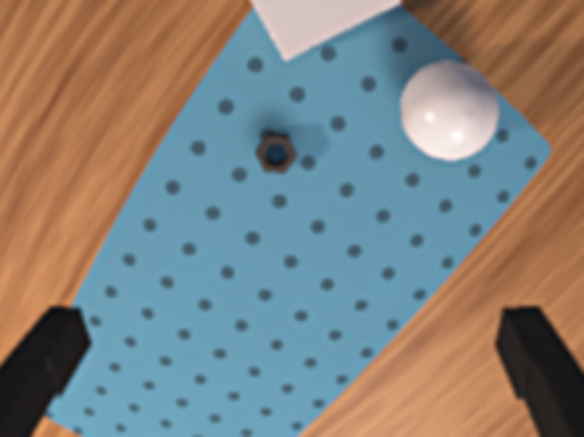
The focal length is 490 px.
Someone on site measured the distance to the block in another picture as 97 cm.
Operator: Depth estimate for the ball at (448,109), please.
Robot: 27.9 cm
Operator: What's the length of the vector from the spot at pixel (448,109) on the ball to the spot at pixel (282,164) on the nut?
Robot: 12.2 cm
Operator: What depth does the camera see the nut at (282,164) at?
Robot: 34.1 cm
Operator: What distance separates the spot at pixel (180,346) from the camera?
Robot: 40.8 cm
